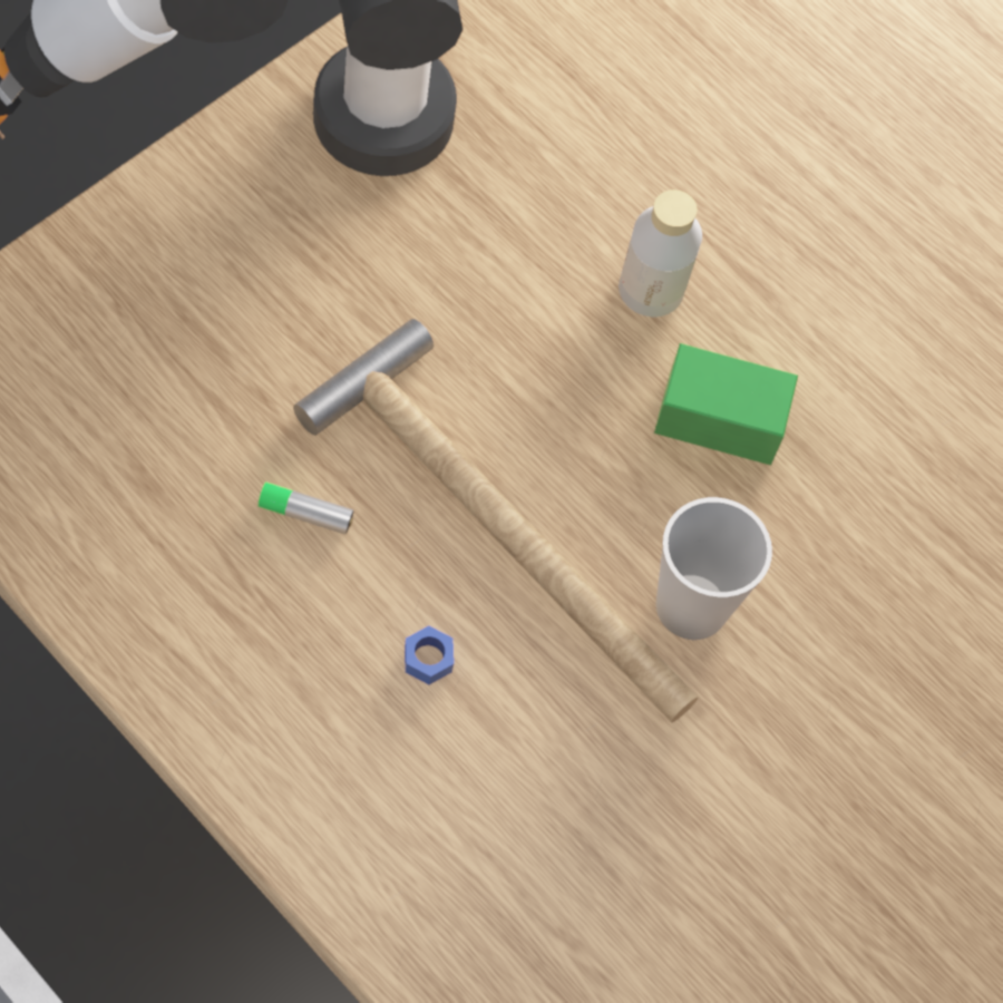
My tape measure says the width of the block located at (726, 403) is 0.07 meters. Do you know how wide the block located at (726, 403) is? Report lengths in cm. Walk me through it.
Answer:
True span ≈ 7.0 cm, as given
There's nothing to calculate: the width is 7.0 cm.
